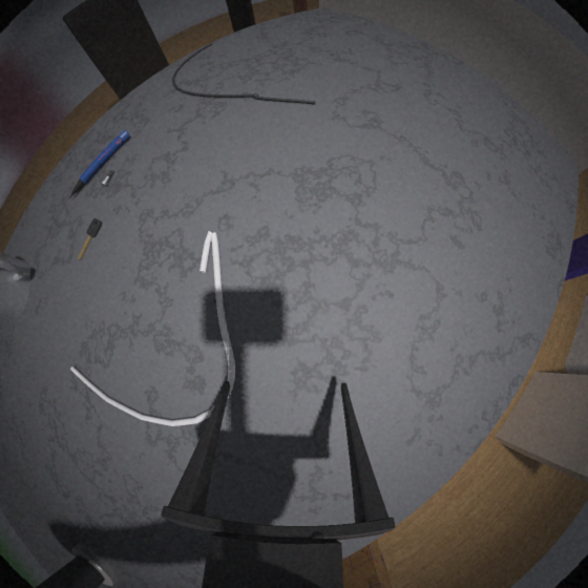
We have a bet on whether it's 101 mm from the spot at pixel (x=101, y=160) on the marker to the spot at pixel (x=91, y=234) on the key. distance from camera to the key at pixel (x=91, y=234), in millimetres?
199

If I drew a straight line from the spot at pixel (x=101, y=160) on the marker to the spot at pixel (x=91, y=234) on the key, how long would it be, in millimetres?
112

